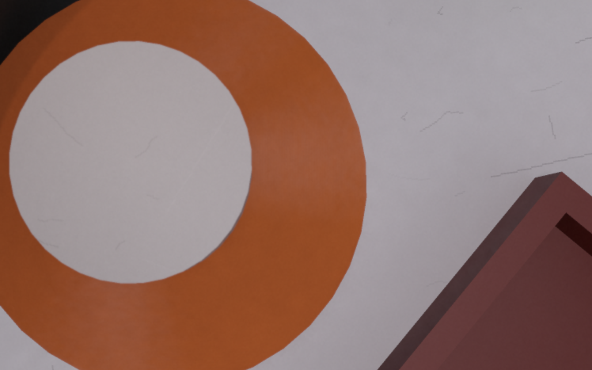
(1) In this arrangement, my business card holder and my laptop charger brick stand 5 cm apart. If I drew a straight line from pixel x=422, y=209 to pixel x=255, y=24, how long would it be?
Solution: 14.7 cm
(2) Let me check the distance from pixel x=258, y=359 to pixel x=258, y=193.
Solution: 4 cm
